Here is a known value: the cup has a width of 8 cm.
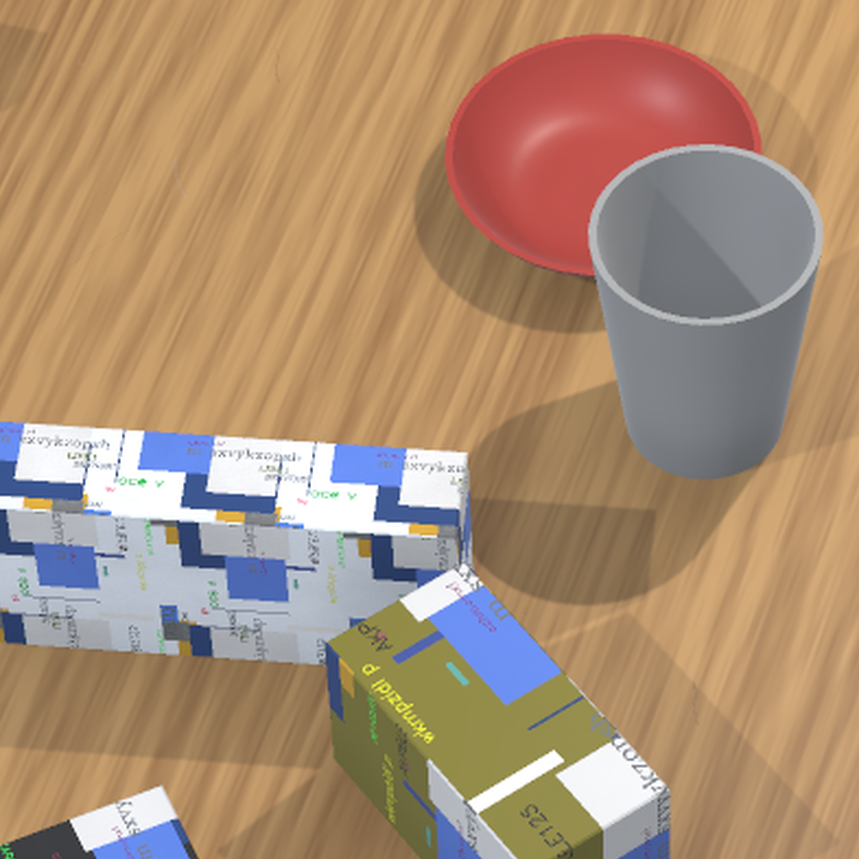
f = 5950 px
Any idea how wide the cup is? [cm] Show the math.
True span ≈ 8.0 cm, as given
There's nothing to calculate: the width is 8.0 cm.
